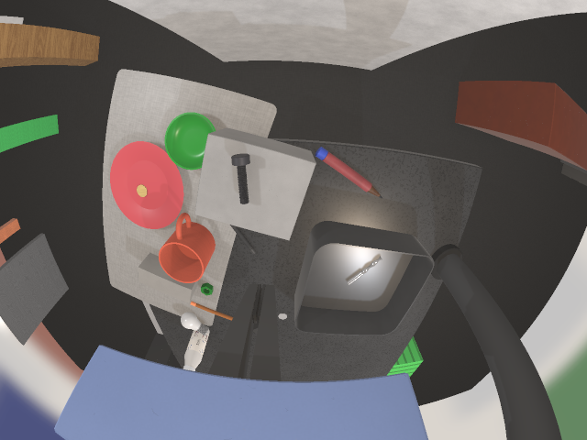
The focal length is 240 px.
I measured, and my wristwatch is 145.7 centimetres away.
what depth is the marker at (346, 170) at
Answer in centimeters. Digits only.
37.6
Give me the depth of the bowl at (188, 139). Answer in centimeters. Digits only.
36.2
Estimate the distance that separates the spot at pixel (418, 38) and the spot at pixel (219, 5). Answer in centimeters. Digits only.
54.5
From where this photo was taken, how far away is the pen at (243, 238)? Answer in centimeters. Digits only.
44.1
